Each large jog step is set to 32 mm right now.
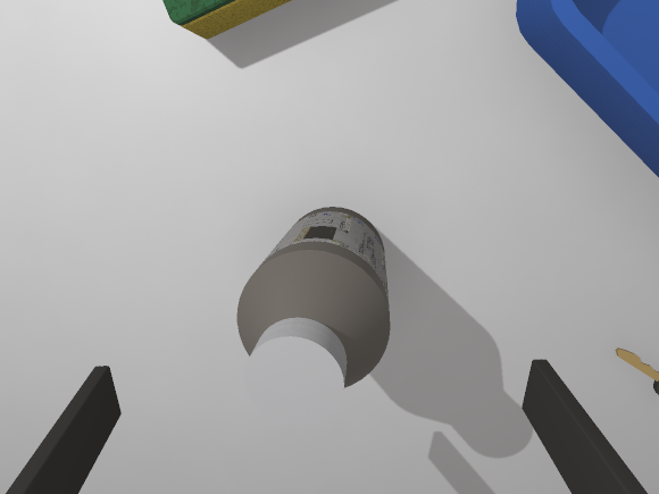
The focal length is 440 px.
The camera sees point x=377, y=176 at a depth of 241 mm.
